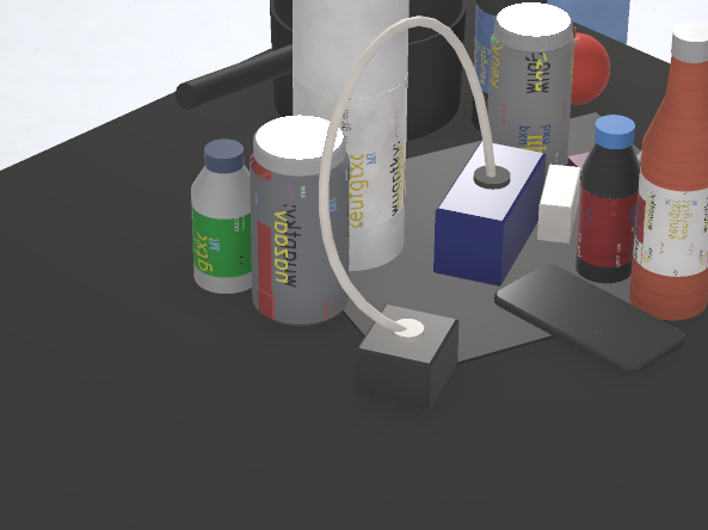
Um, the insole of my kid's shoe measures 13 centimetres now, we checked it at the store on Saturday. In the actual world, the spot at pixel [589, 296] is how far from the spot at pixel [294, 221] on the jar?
24 centimetres
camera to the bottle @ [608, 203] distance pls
182 centimetres
